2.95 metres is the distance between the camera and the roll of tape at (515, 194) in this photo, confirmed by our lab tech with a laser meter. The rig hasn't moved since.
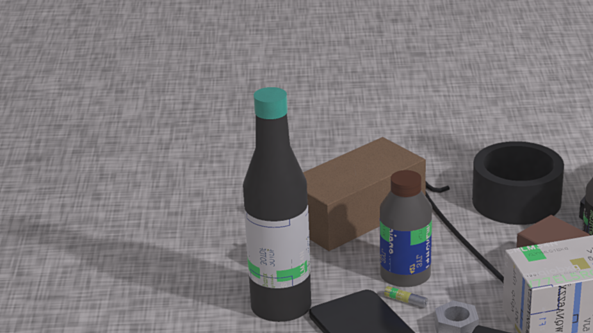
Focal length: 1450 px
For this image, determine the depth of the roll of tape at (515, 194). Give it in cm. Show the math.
Distance = 295.0 cm (your figure)
No estimate is needed, so the answer is 295.0 cm.
